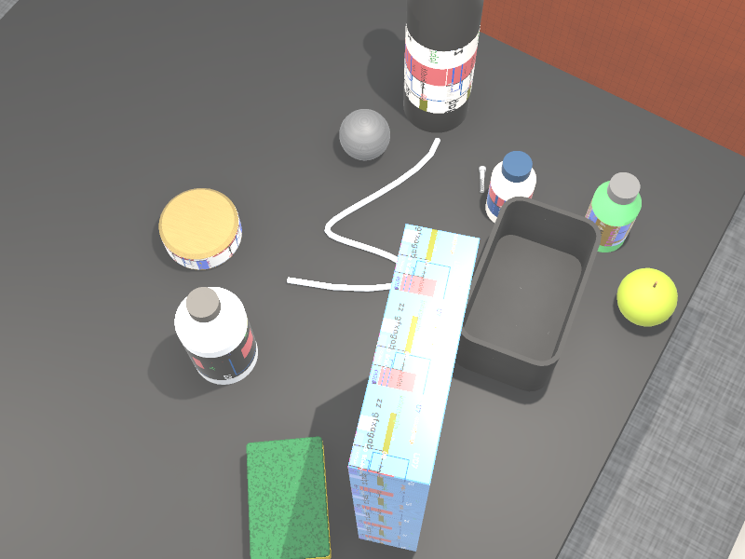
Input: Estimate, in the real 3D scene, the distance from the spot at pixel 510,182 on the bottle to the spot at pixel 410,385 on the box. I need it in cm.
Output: That's roughly 38 cm.
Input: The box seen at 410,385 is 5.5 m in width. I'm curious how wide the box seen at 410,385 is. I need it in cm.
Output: I think there's been a mix-up: it looks like 5.5 cm, not 5.5 m.
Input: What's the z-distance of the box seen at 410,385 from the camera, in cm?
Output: 65.8 cm.
